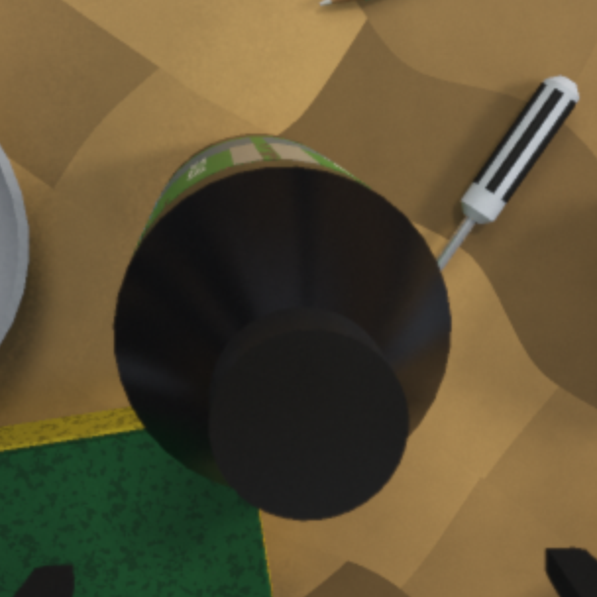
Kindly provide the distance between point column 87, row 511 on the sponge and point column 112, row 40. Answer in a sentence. The distance from point column 87, row 511 on the sponge to point column 112, row 40 is 0.145 metres.
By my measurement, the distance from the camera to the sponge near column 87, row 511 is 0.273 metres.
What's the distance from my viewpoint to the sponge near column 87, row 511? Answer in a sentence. Measured from the camera, the sponge near column 87, row 511 is 0.273 metres away.
